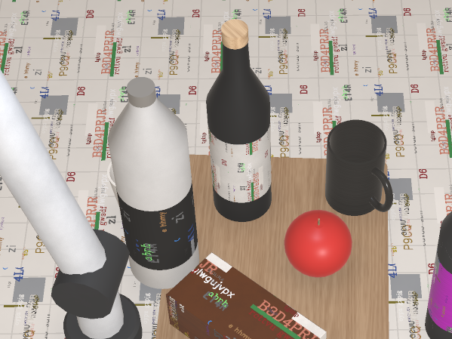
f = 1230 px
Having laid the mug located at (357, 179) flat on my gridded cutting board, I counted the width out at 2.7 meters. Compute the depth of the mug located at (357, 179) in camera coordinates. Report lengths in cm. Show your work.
2.7 meters can't be right, so I'll go by the picture.
Actual size ≈ 7.2 cm
Opposite edges: (326, 167), (383, 167)
Apparent size = 383 − 326 = 57 px
Distance = focal length × actual size ÷ apparent size = 1230 × 7.2 ÷ 57 = 155.4 cm
